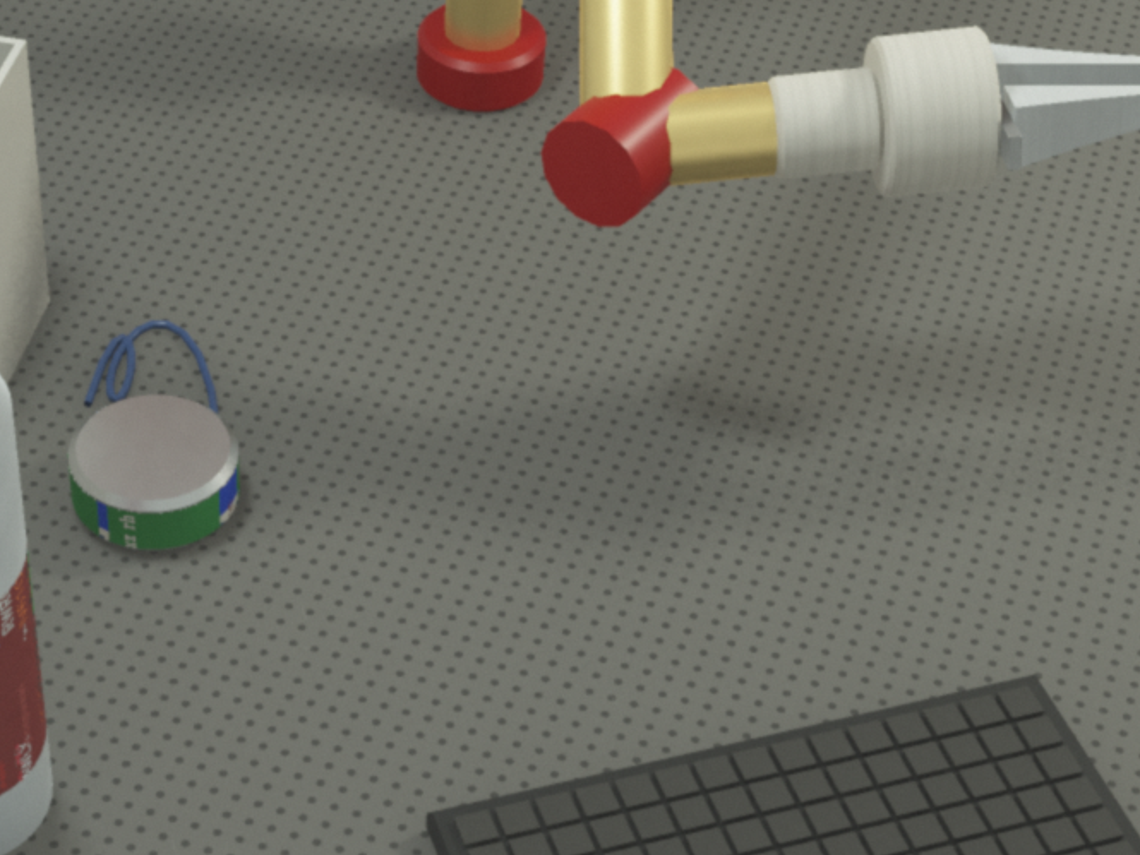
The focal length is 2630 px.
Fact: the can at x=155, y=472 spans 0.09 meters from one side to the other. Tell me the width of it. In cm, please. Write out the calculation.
True span = 9.0 cm, as given
So the width is 9.0 cm.
